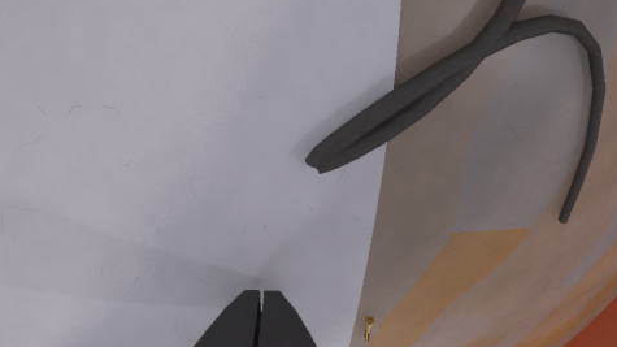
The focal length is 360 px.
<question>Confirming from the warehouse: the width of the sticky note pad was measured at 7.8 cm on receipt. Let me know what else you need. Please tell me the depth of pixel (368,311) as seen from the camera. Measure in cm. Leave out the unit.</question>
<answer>15.4</answer>
